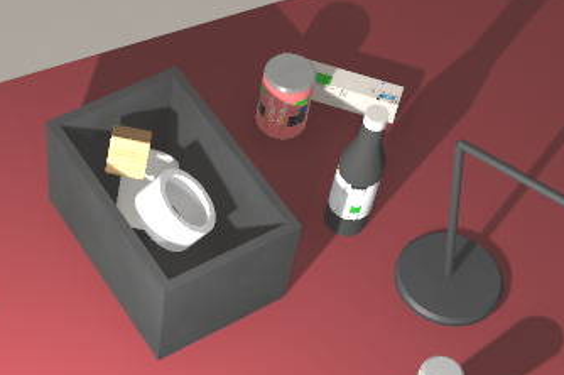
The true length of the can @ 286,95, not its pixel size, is 0.12 metres.
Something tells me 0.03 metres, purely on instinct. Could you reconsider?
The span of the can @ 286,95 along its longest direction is 0.12 metres.
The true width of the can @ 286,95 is 0.07 metres.
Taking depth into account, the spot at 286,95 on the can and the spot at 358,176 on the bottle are 0.19 metres apart.
